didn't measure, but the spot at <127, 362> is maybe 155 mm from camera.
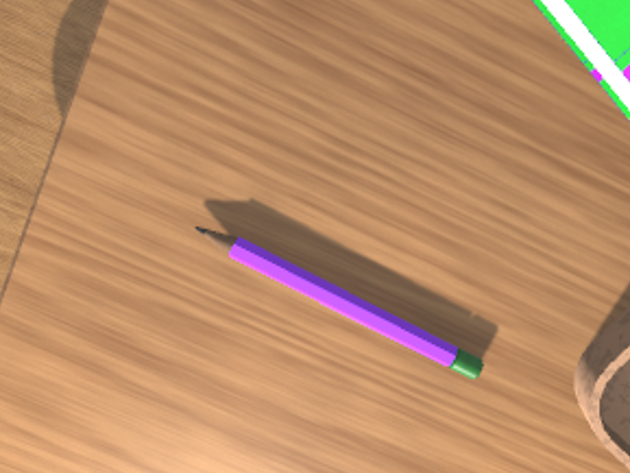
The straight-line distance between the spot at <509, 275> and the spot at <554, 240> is 19 mm.
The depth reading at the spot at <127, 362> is 257 mm.
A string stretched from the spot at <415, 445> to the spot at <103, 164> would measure 142 mm.
